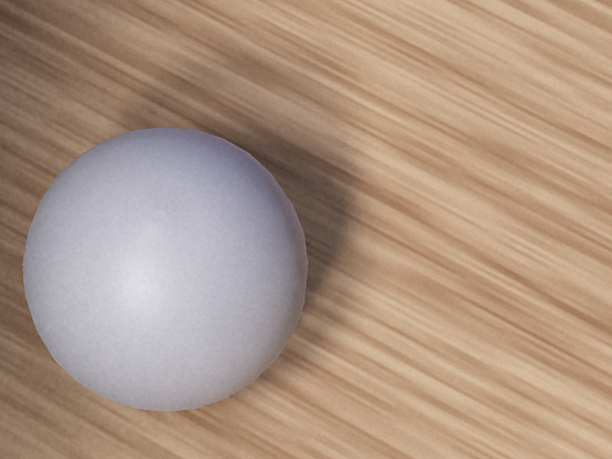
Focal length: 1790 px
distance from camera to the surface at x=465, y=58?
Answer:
About 408 millimetres from the camera.
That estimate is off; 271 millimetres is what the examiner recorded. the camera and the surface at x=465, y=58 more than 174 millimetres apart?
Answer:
Yes
